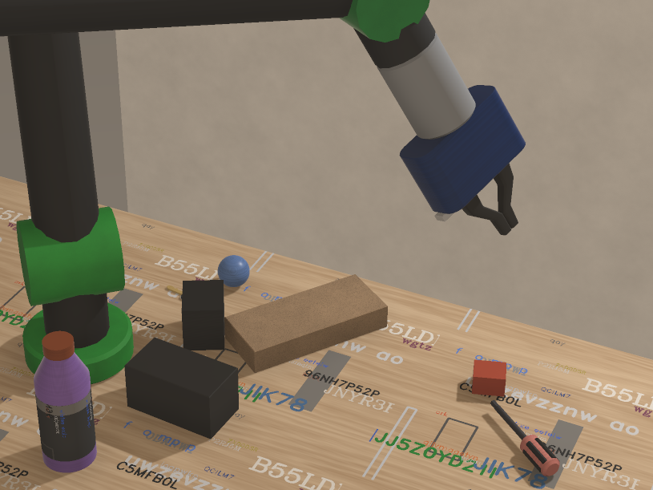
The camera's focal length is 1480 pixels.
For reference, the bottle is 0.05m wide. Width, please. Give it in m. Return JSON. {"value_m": 0.05}
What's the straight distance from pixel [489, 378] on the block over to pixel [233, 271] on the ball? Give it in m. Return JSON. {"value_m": 0.31}
